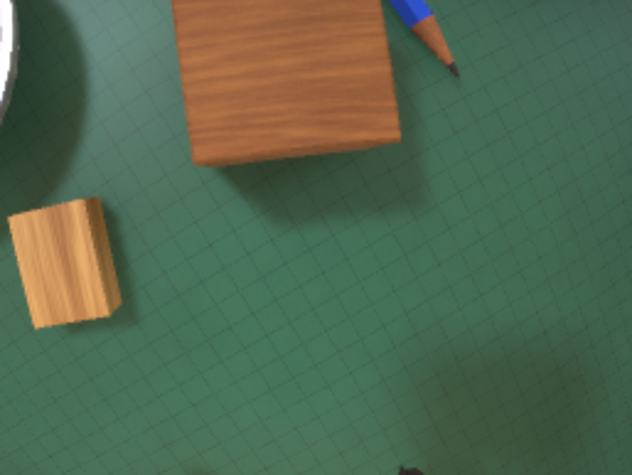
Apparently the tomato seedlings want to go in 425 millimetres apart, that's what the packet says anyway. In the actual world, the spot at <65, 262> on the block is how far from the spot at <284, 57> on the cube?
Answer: 85 millimetres
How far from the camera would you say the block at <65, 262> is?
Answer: 139 millimetres
